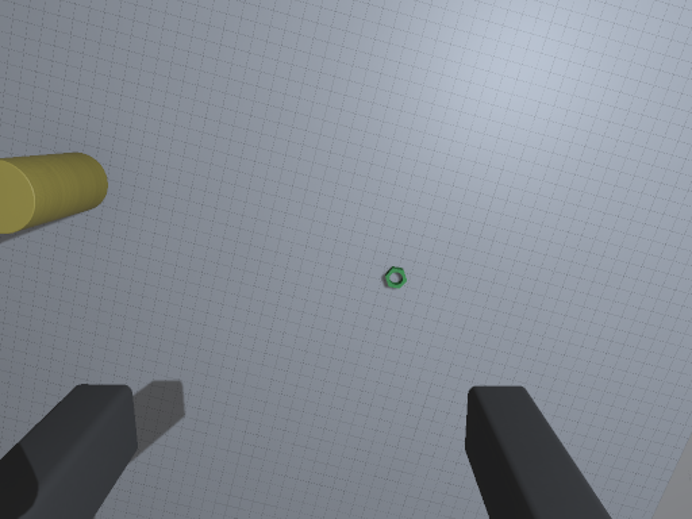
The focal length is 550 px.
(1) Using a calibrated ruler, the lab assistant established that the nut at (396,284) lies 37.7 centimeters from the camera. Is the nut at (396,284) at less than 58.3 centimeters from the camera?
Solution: Yep.
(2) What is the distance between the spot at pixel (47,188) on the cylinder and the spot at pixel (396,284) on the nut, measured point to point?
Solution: I get 21.9 centimeters.
